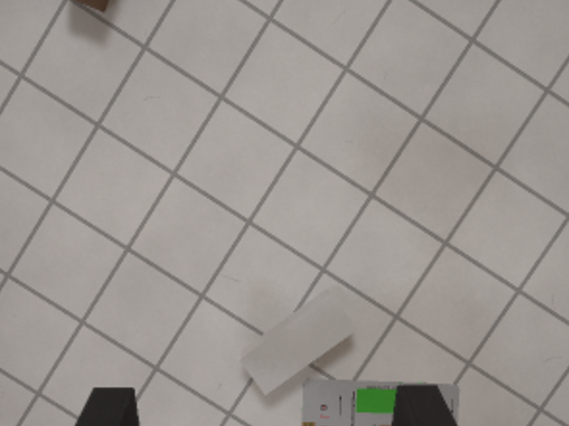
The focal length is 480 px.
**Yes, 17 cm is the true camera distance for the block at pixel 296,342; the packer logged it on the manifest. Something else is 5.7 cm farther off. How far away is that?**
22.7 cm

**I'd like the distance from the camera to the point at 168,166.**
19 cm

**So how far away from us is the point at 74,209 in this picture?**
18.9 cm

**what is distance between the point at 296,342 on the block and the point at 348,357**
2.9 cm

